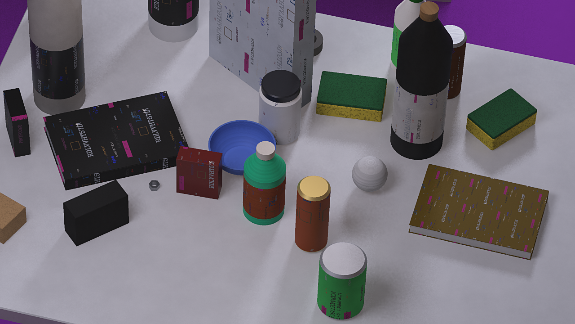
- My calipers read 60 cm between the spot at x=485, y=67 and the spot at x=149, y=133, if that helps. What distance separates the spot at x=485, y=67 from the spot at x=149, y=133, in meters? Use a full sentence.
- The vector from the spot at x=485, y=67 to the spot at x=149, y=133 has a length of 0.6 metres.
